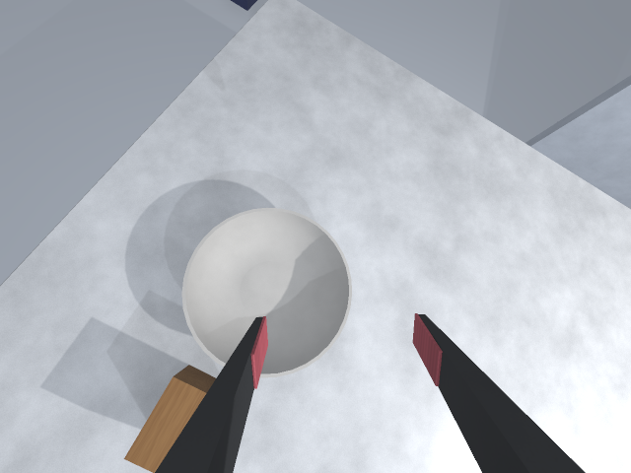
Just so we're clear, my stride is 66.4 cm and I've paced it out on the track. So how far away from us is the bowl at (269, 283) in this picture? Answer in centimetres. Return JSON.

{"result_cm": 30.6}

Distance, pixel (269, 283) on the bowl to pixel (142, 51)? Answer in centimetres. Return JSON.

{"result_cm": 148.4}

